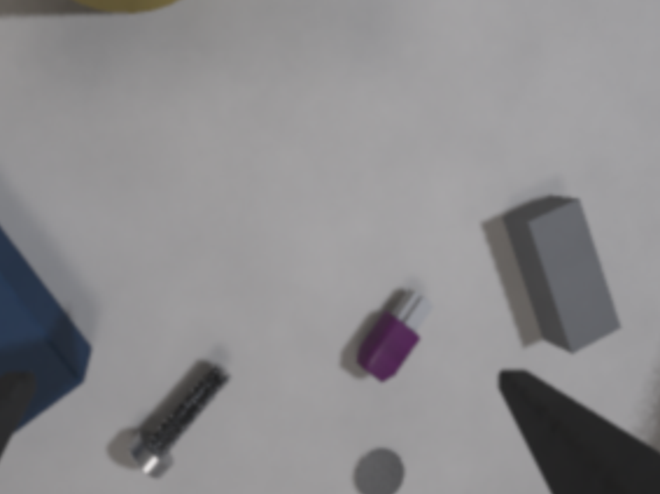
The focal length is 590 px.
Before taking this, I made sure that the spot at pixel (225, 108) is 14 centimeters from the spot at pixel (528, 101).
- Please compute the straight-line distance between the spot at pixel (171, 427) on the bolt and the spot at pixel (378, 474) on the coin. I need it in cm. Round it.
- 9 centimeters
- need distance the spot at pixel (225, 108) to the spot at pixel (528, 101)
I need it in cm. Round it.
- 14 centimeters
